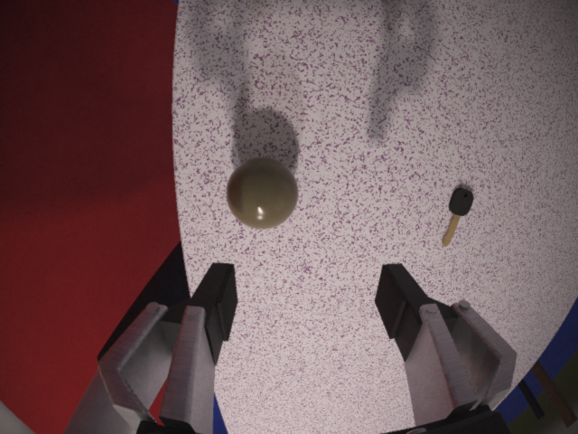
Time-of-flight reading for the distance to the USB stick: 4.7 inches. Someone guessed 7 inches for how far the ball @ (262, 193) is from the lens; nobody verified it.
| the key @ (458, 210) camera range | 7 inches |
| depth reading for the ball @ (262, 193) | 5 inches |
